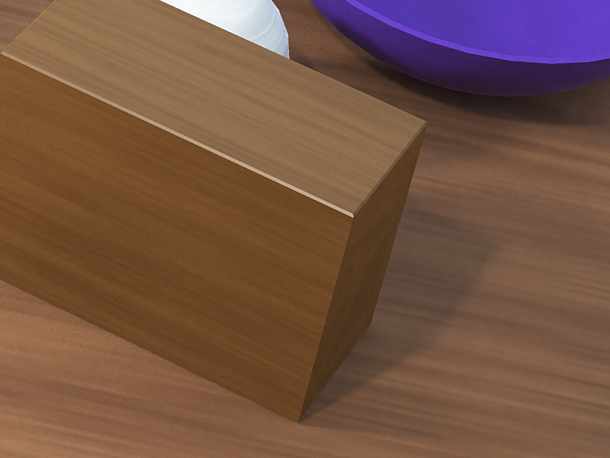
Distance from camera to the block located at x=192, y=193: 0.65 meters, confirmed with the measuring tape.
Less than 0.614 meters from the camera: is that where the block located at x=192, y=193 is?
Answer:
no
